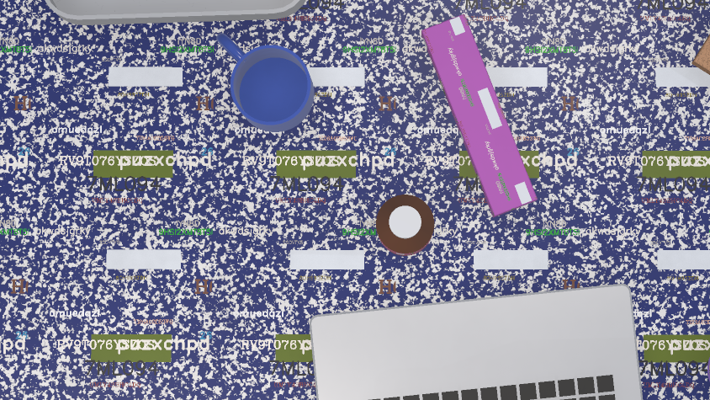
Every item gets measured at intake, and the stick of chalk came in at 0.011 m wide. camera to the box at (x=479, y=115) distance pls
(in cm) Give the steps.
Physical size: about 4.6 cm
Opposite edges: (457, 124), (501, 106)
Apparent size = sqrt((501 - 457)^2 + (124 - 106)^2) = 48 px
Focal length: about 2250 px
Depth = focal length * physical size / apparent size = 2250 * 4.6 / 48 = 215.6 cm
